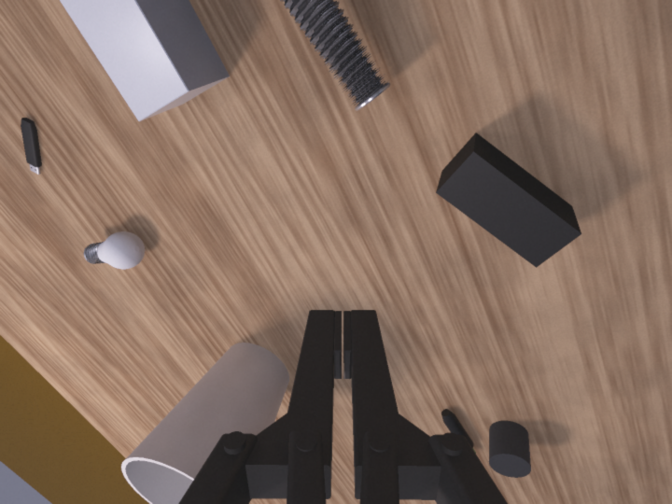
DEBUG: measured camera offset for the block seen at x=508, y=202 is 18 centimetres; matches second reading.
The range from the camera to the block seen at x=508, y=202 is 18 centimetres.
